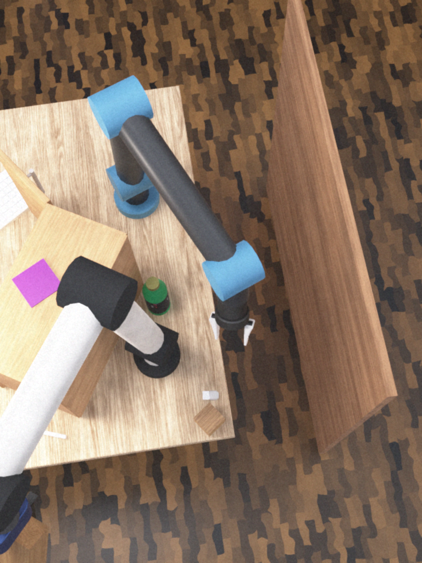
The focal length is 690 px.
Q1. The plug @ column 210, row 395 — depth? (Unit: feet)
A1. 5.2 feet

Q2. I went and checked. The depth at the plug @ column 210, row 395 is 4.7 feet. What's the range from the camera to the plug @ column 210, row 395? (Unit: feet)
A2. 4.7 feet

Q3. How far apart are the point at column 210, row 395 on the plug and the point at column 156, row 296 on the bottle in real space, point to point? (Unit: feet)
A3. 0.8 feet

